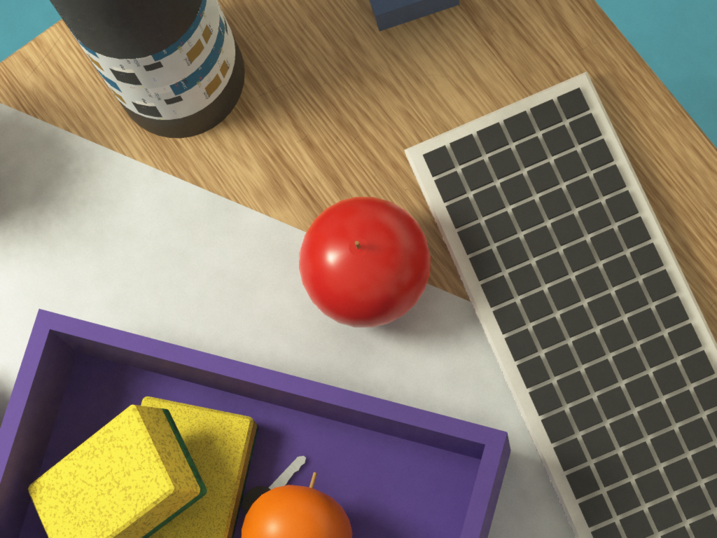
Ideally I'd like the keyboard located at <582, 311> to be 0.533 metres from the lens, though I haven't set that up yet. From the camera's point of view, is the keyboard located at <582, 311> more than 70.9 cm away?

yep

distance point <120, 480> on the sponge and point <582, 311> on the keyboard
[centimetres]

30.8

